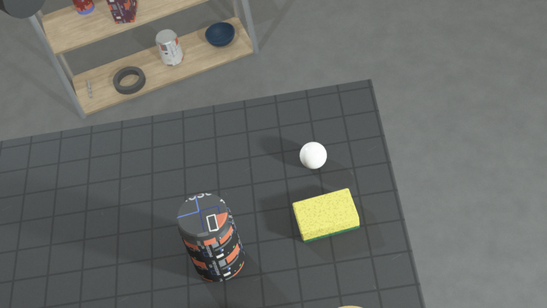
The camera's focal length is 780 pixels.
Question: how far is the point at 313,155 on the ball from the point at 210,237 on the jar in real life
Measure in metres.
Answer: 0.24

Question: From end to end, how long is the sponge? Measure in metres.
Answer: 0.086

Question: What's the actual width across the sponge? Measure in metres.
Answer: 0.061

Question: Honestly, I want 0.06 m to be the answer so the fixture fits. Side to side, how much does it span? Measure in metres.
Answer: 0.061

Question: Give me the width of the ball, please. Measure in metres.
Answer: 0.041

